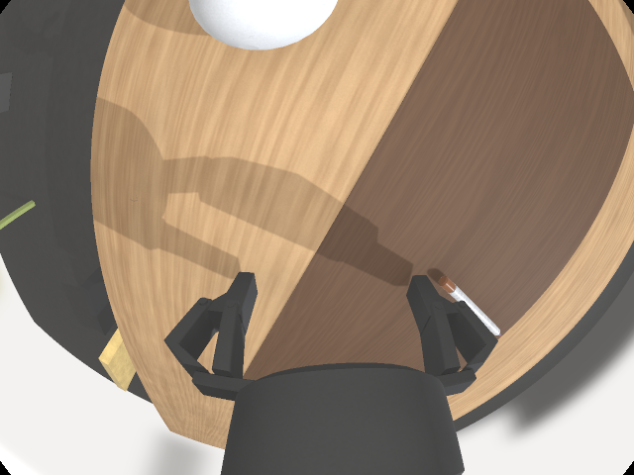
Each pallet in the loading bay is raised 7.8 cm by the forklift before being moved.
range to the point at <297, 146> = 10.4 cm.
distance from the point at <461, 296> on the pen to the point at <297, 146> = 13.7 cm.
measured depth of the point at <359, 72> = 8.6 cm.
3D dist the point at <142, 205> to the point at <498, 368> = 40.3 cm.
